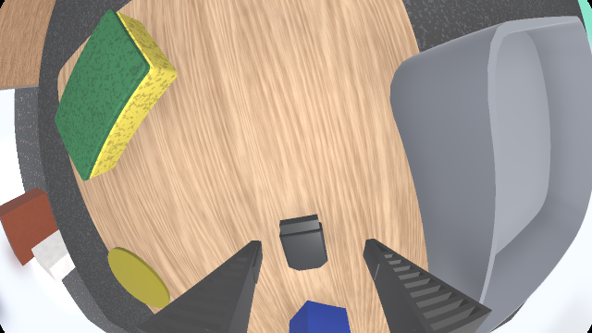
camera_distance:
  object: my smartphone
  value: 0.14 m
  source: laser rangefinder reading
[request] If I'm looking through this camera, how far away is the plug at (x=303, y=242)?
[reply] 0.125 m
